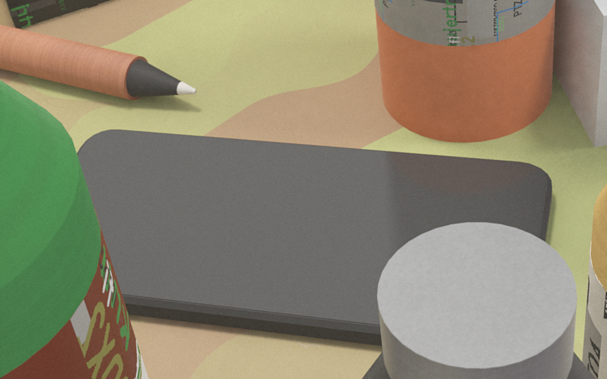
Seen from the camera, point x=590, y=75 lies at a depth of 0.378 meters.
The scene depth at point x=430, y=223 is 0.359 meters.
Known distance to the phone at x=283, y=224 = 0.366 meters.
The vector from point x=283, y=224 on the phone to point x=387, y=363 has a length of 0.185 meters.
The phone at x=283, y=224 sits 0.366 meters from the camera.
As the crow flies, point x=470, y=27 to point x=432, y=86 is 0.027 meters.
